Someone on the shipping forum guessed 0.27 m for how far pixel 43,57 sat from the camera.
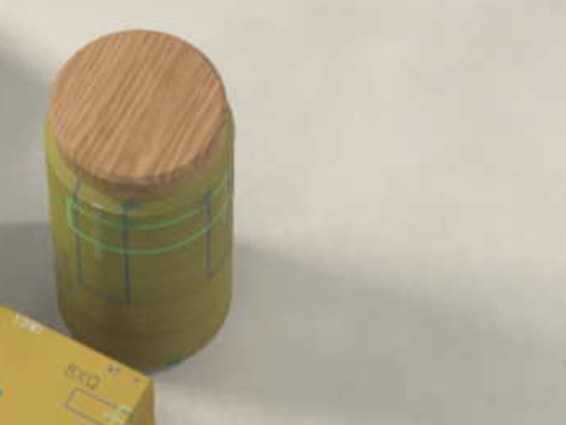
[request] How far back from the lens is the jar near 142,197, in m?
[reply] Approx. 1.24 m.
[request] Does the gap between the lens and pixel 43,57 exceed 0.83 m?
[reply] Yep.
